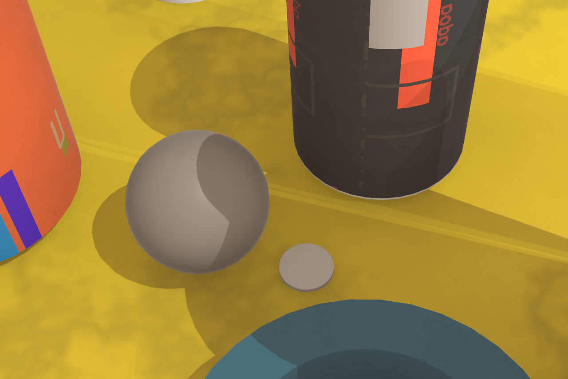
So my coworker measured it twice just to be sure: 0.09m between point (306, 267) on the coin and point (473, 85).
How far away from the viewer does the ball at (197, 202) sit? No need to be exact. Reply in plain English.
Depth: 0.28m.
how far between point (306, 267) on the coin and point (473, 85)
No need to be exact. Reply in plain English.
The answer is 0.09m.
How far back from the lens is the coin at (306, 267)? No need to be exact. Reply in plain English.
The camera is 0.32m from the coin at (306, 267).
